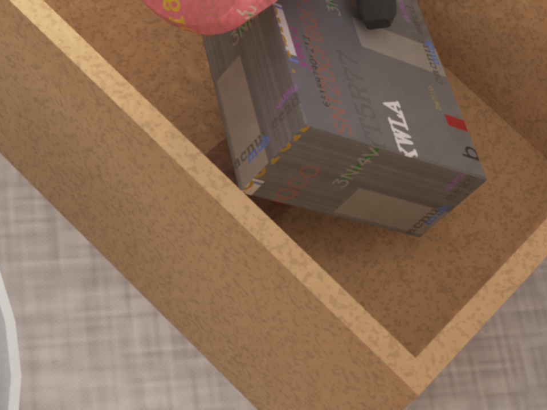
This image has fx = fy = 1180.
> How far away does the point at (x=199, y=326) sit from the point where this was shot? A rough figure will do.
Approximately 48 cm.
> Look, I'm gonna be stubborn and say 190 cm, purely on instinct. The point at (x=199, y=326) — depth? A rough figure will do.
That's 48 cm.
